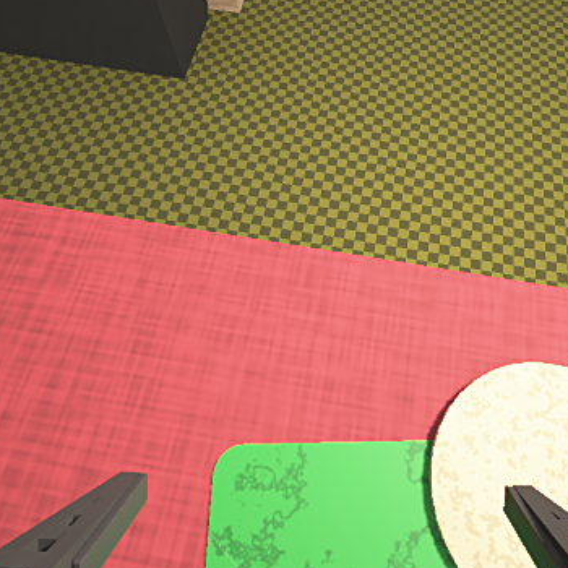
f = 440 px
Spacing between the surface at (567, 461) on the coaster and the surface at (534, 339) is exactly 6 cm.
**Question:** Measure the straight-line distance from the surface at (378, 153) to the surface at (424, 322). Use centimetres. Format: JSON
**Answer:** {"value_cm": 118.7}

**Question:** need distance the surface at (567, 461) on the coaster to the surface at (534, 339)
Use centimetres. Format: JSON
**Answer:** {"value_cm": 6}

